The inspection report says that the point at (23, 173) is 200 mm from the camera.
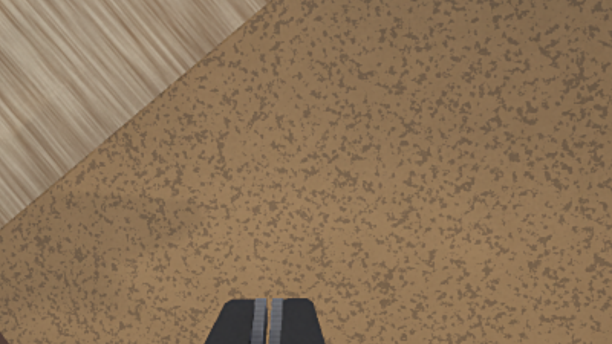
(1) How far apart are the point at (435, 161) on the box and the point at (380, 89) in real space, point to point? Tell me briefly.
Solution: I get 21 mm.
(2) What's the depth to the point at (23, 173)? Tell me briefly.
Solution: That's 200 mm.
